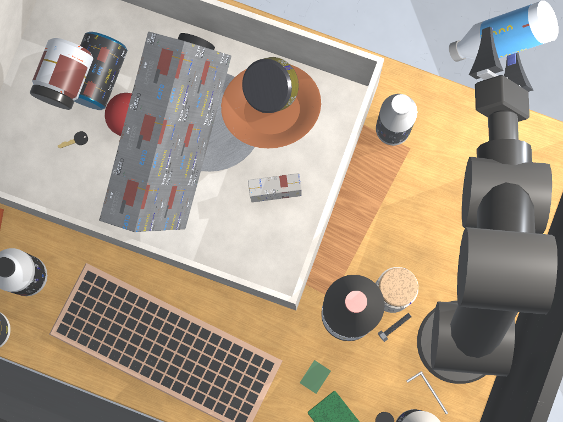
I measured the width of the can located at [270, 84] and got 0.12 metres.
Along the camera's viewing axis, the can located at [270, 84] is 2.56 metres out.
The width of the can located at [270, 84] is 0.12 metres.
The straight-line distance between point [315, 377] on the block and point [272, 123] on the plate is 0.55 metres.
